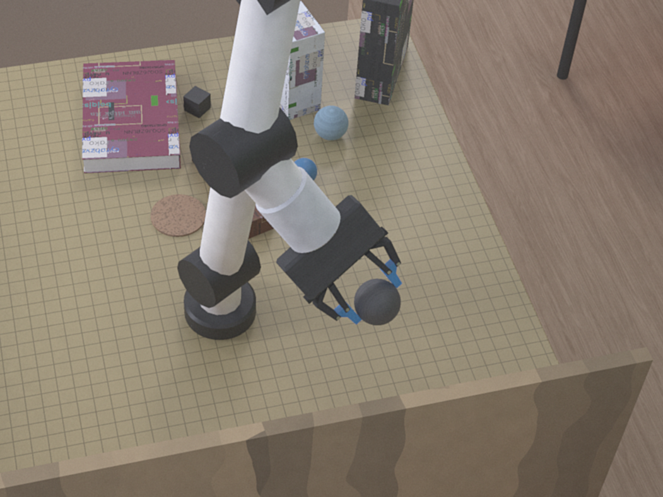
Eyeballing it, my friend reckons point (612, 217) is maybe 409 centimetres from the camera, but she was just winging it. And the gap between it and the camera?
296 centimetres
